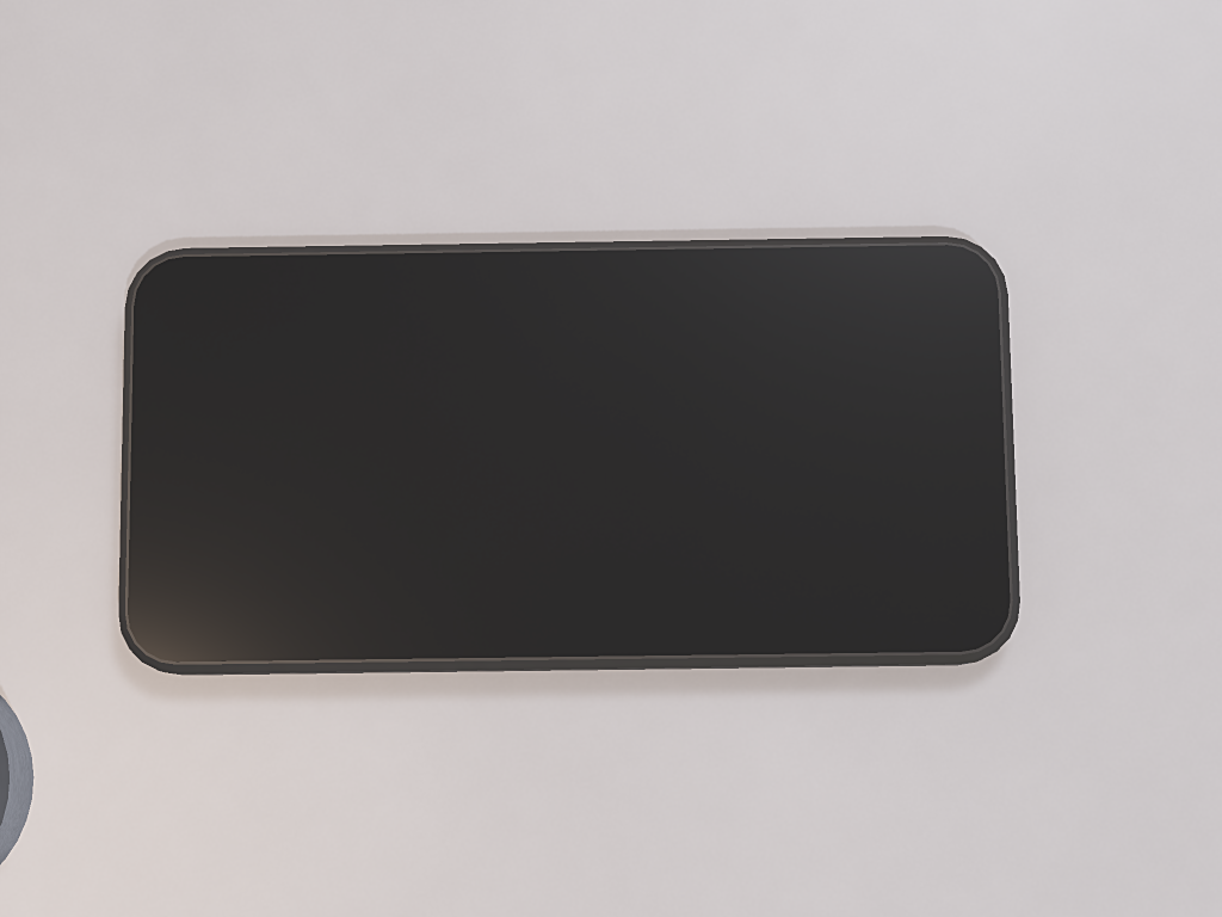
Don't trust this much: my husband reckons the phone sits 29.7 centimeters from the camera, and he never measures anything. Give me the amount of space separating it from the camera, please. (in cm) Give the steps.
Real size ~ 7.5 cm
Endpoints: (564, 242), (570, 669)
Apparent size = sqrt((570 - 564)**2 + (669 - 242)**2) = 427 px
Focal length ~ 2210 px
Depth = focal length * real size / apparent size = 2210 * 7.5 / 427 = 38.8 cm
